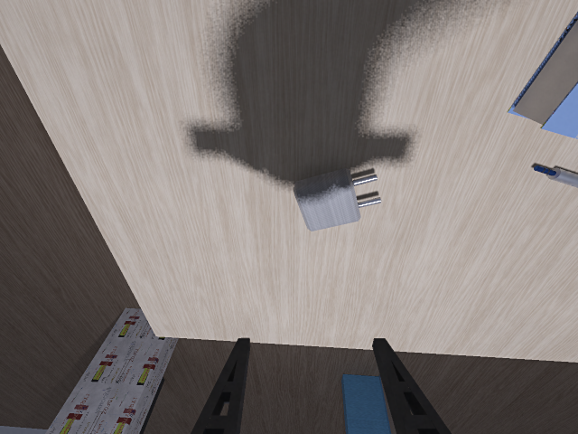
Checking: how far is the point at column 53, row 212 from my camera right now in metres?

1.397 meters from the camera.

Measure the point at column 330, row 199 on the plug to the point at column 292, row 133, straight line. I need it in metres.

Just about 0.051 meters.

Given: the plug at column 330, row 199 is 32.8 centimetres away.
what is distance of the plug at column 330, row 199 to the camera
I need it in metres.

The camera is 0.328 meters from the plug at column 330, row 199.

